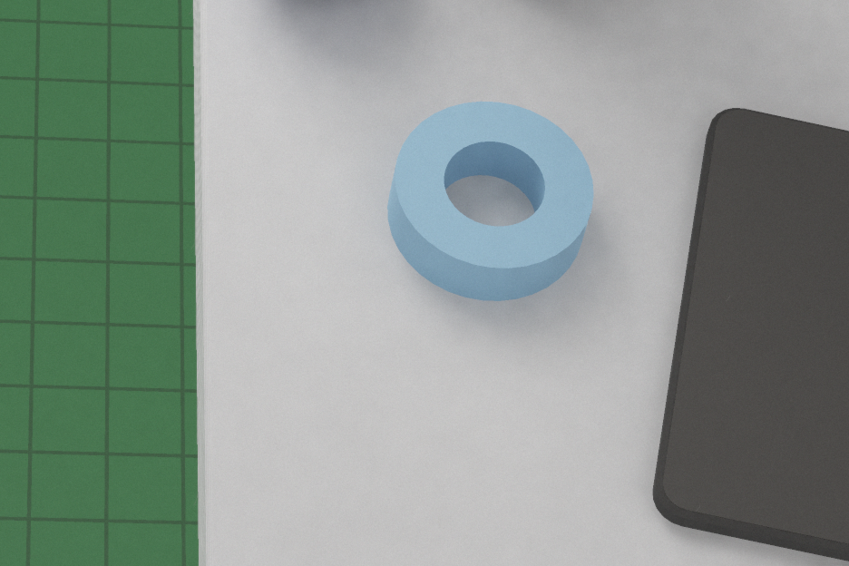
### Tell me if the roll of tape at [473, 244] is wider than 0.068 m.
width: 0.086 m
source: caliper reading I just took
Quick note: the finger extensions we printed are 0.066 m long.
Yes.

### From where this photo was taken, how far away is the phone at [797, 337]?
Approximately 1.636 m.

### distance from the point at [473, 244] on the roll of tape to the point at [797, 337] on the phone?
Approximately 0.147 m.

